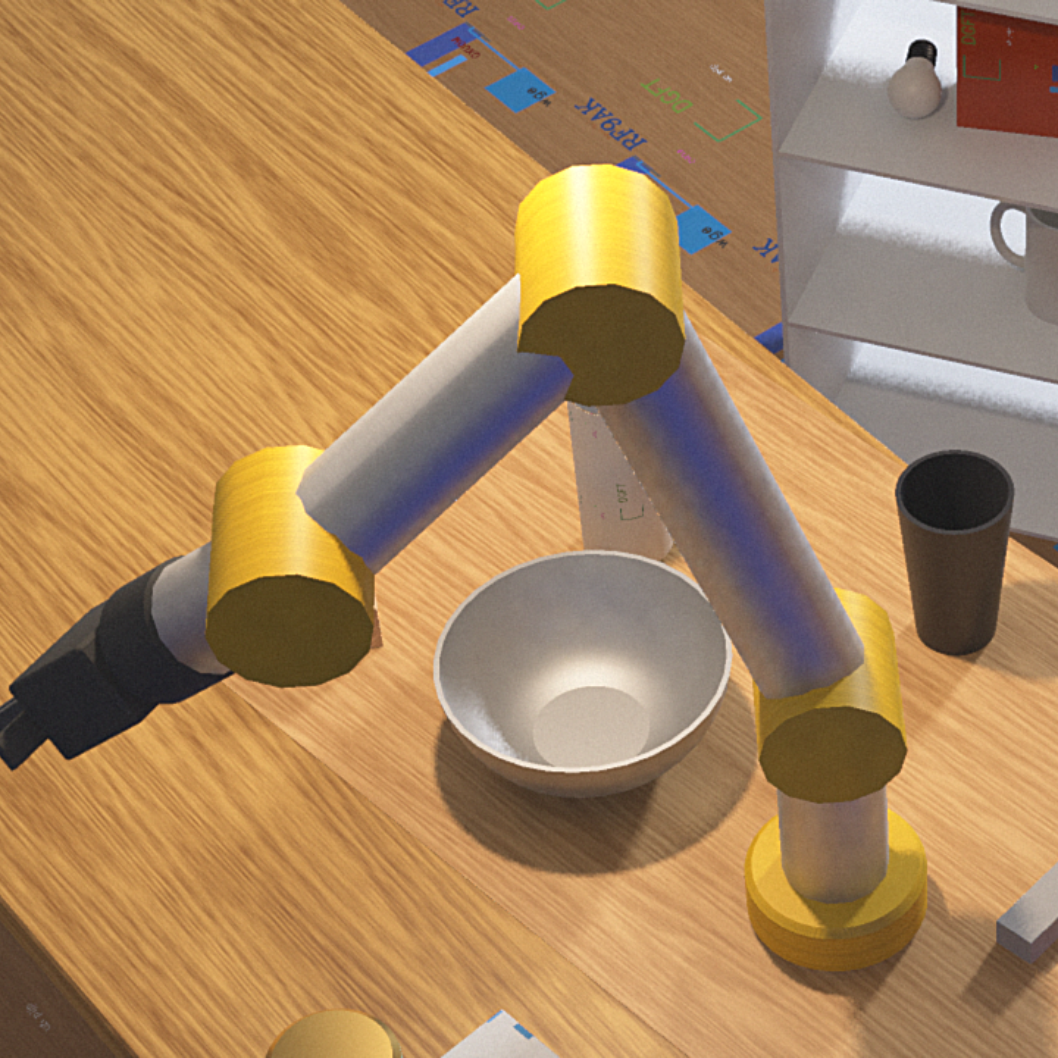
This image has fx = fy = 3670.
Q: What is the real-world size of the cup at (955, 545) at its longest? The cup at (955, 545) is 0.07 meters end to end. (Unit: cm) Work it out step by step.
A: Real size ≈ 7.0 cm (as stated)
No estimate is needed, so the answer is 7.0 cm.
